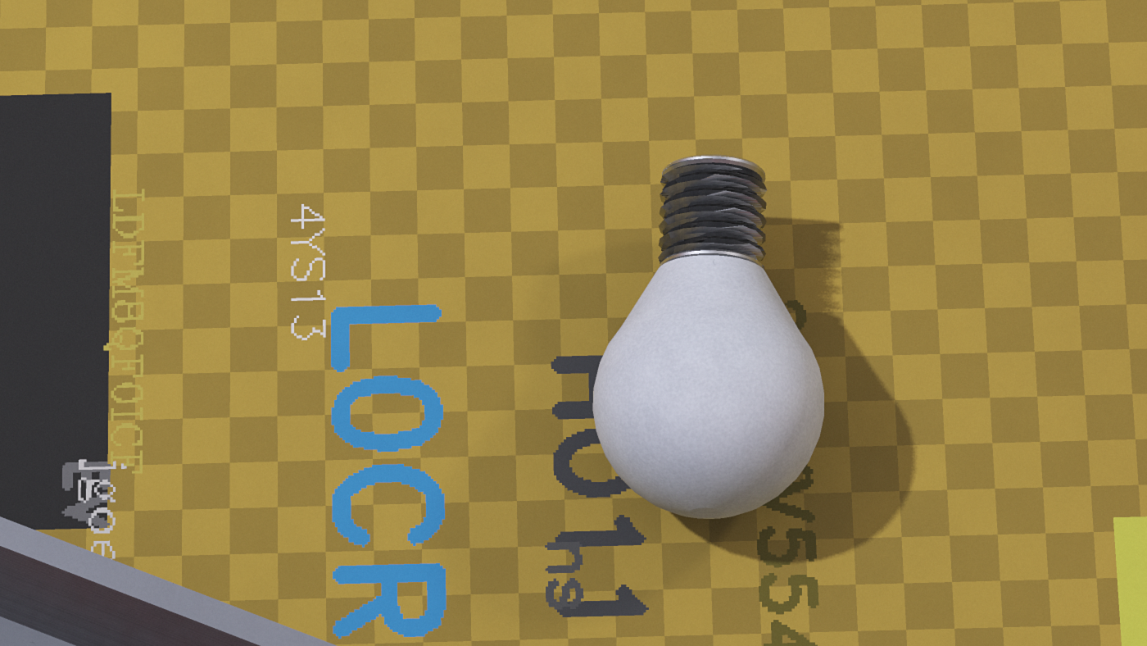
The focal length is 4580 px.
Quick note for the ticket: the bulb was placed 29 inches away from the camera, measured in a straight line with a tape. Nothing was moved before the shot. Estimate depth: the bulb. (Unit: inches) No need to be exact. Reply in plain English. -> 29 inches from the camera.
